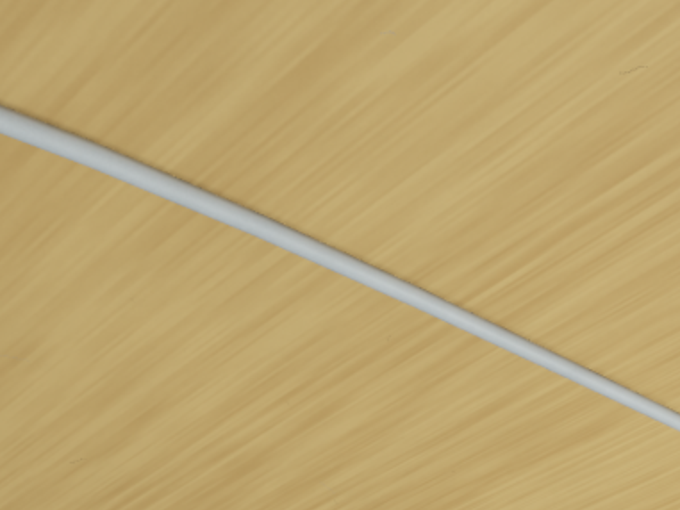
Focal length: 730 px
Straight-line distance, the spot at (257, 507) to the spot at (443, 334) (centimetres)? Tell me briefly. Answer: Close to 13.1 cm.
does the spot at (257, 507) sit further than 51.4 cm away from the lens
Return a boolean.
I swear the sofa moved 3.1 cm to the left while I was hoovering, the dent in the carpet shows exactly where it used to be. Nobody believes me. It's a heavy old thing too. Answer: false
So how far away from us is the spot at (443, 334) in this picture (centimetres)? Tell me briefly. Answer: That's 26.3 cm.
